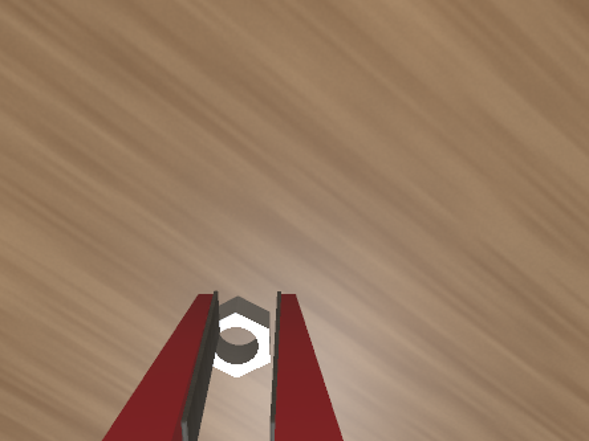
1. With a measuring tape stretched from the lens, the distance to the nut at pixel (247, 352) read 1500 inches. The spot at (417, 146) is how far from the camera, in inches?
5.4 inches
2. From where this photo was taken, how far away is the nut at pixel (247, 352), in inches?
It looks closer to 6 inches, so I'd double-check that 1500 inches.
